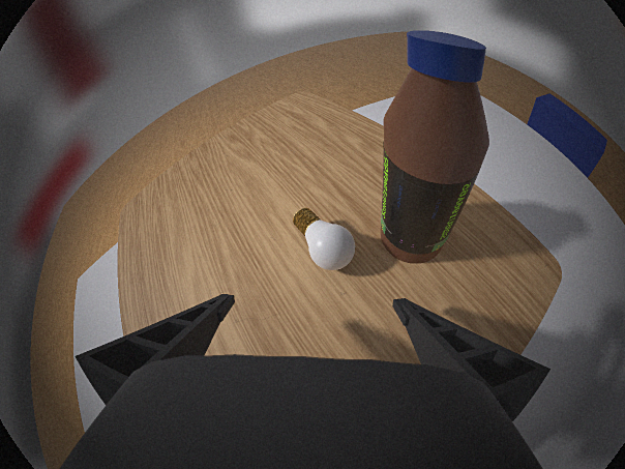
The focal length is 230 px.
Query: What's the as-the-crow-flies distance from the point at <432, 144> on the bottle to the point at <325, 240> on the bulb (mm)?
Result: 85
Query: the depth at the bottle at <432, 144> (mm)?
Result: 72
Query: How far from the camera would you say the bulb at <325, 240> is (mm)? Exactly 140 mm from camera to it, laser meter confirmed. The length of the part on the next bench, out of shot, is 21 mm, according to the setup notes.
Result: 140
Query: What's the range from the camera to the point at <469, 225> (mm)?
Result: 154
